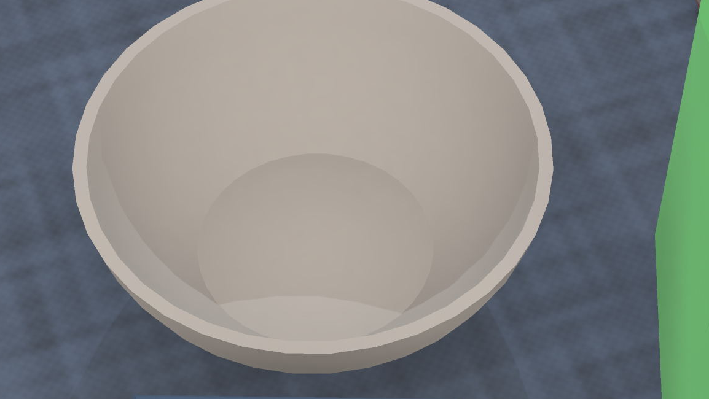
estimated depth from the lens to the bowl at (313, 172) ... 487 millimetres
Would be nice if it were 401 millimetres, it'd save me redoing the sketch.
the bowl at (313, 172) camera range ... 487 millimetres
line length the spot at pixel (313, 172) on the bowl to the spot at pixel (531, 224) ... 71 millimetres
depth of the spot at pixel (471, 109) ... 474 millimetres
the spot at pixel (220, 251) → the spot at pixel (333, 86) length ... 49 millimetres
